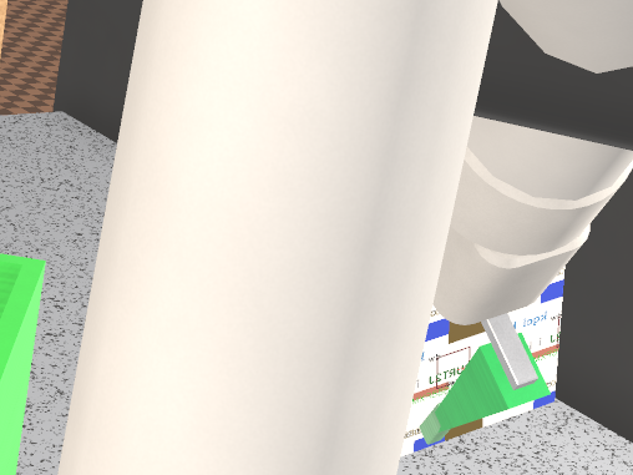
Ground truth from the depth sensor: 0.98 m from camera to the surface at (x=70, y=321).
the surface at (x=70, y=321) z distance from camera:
0.98 m
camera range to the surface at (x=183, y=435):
0.319 m
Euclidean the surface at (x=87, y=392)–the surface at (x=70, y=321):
0.652 m
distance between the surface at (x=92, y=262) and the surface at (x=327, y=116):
0.766 m
